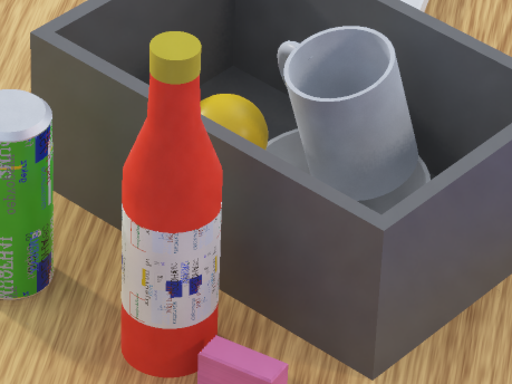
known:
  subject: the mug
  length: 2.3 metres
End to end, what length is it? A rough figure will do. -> About 0.1 metres, going by the photo. Is 2.3 metres a typo?
